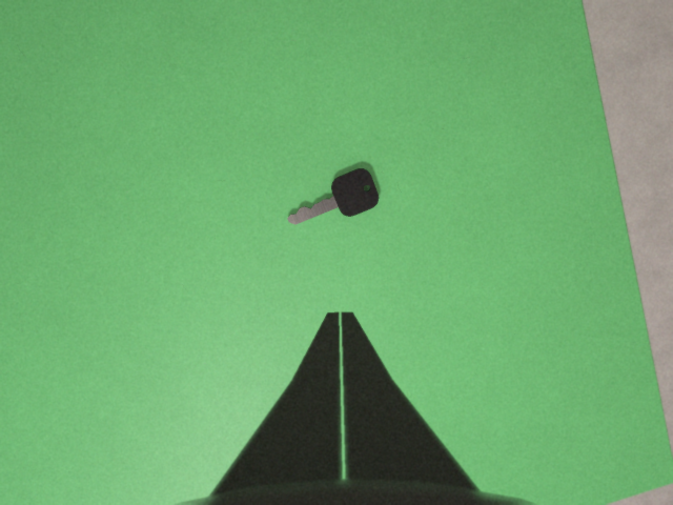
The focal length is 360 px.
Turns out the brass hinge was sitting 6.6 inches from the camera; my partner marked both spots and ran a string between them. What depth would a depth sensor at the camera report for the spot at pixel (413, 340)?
around 10 inches
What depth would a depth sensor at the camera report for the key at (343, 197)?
around 8.4 inches
